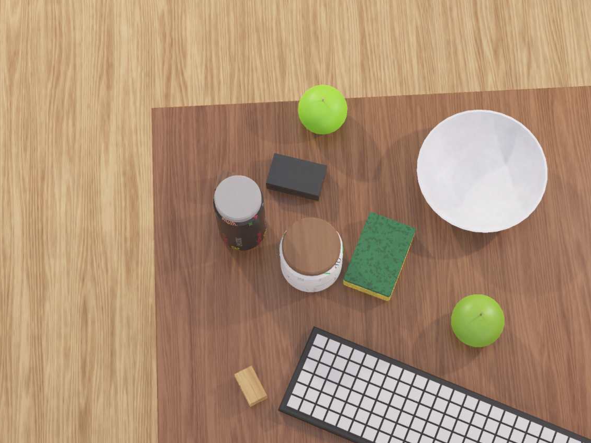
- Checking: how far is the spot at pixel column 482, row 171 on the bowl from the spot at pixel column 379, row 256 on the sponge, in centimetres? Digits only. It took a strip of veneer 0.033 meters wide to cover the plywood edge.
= 21
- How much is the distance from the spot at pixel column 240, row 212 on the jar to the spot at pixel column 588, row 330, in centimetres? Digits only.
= 53
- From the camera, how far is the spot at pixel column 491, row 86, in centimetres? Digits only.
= 279
